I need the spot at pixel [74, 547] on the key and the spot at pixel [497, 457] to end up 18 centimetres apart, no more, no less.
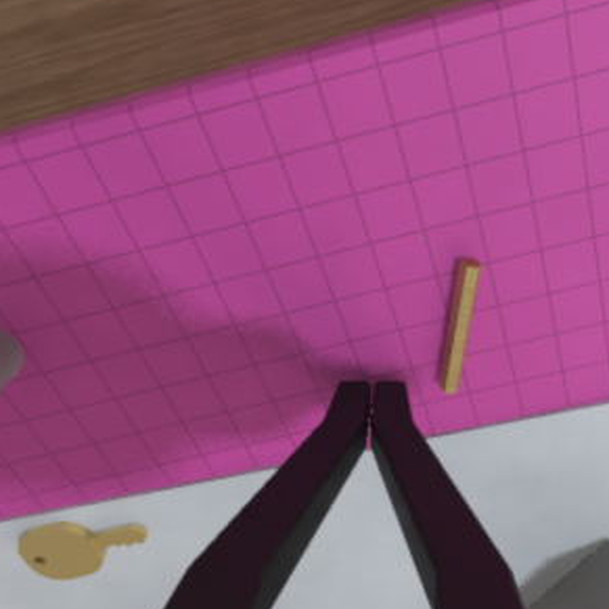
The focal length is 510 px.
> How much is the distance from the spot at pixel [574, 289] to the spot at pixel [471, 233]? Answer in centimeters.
Roughly 3.6cm in a straight line.
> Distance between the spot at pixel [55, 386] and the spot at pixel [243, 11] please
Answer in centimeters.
It comes to 68cm.
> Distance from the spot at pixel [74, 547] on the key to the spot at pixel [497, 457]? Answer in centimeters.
Approximately 14.6cm.
